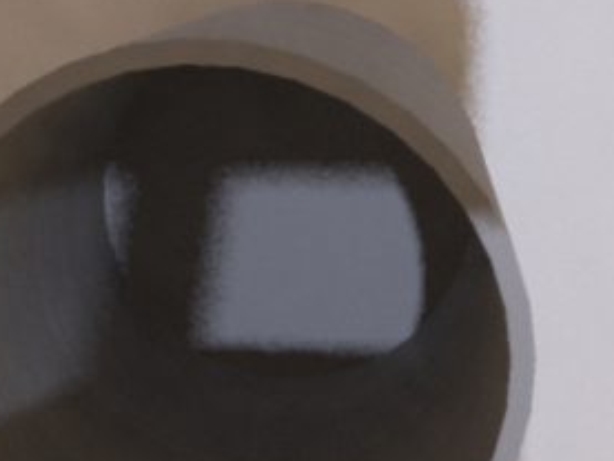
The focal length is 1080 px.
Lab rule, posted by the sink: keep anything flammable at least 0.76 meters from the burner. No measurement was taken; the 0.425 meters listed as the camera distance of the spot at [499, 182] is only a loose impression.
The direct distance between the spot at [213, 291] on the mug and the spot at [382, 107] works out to 0.106 meters.
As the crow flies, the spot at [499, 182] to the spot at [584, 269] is 0.025 meters.
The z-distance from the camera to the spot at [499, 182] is 0.215 meters.
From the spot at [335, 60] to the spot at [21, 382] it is 0.074 meters.
